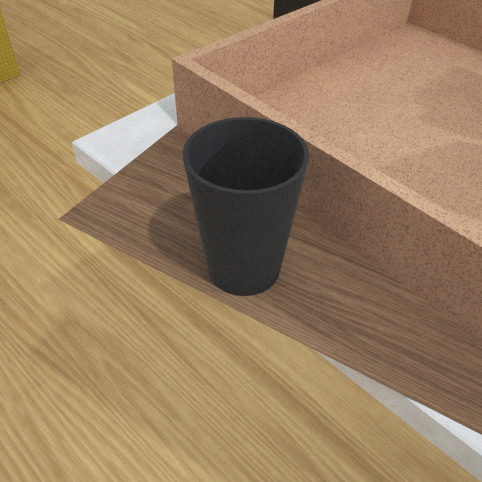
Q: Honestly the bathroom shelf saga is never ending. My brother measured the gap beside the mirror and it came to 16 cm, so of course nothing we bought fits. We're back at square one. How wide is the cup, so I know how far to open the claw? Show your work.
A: Depth ≈ 36.2 cm
Opposite edges: (190, 191), (293, 218)
Apparent span = √((293 - 190)² + (218 - 191)²) = 106 px
Focal length ≈ 550 px
Physical span = depth · apparent span / focal length = 36.2 · 106 / 550 = 7.0 cm
